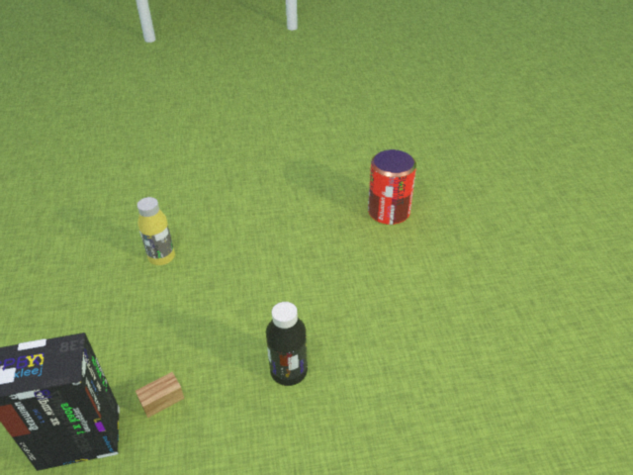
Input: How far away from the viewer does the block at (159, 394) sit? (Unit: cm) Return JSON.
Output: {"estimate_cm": 73.6}
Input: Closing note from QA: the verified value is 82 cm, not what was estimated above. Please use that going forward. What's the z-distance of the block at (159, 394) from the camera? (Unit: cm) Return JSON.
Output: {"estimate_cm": 82}
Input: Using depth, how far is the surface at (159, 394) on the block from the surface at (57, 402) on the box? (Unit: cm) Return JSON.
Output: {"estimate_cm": 16.1}
